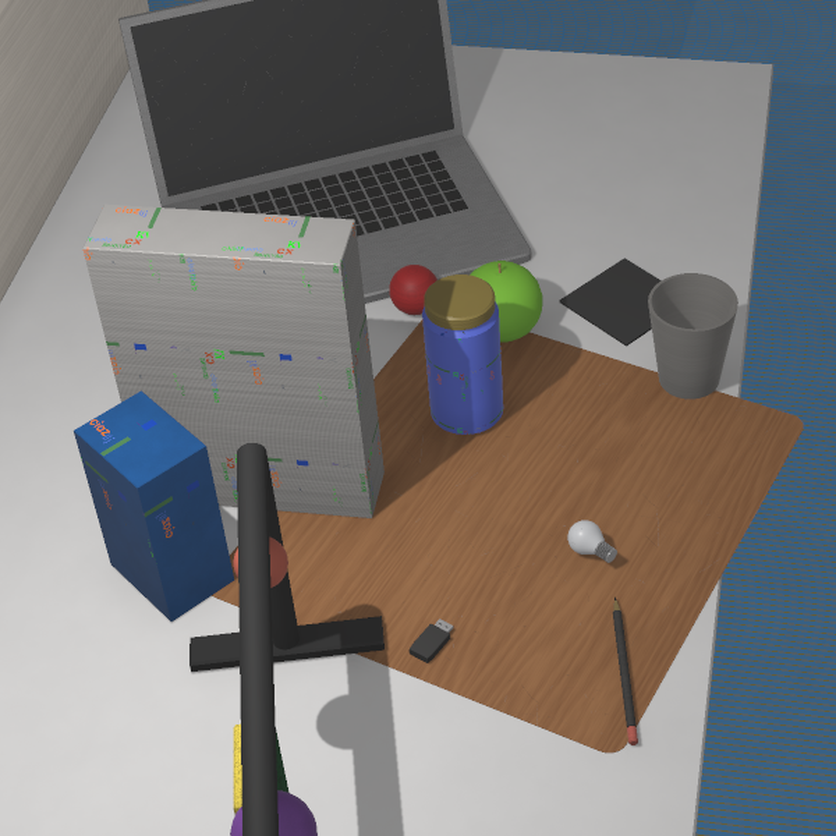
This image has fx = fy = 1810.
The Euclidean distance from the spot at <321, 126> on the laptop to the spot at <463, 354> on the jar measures 0.46 m.
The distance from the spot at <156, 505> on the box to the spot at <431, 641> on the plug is 0.25 m.
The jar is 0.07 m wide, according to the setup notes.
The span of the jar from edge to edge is 0.07 m.
